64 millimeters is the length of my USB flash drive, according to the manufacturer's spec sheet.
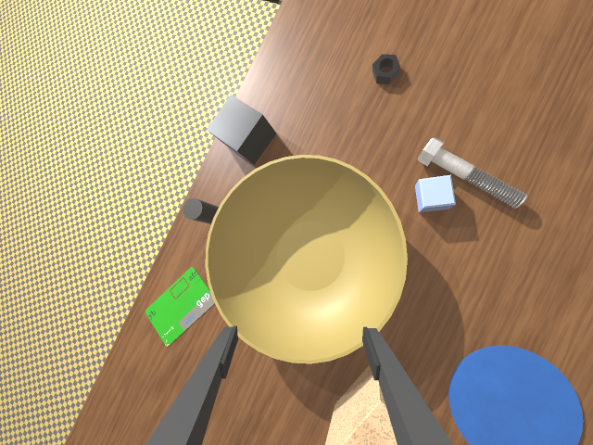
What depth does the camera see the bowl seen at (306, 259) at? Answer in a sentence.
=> The depth of the bowl seen at (306, 259) is 317 millimeters.
